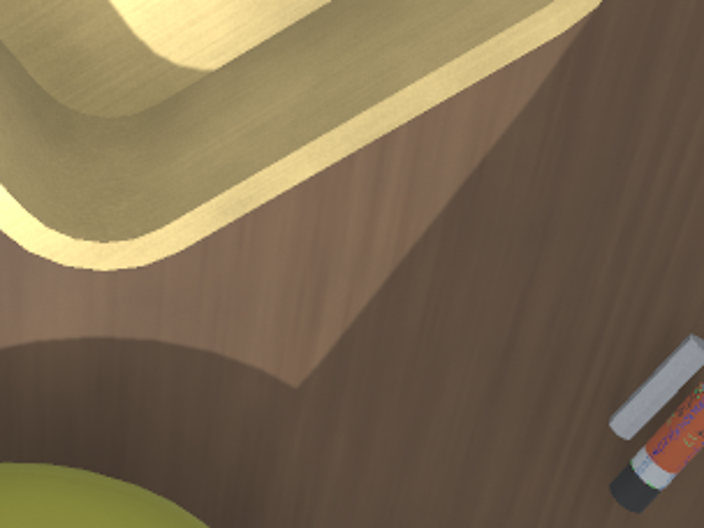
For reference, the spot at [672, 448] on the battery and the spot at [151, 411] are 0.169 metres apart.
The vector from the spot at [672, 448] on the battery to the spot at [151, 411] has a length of 0.169 metres.
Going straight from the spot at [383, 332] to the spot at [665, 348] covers 0.094 metres.
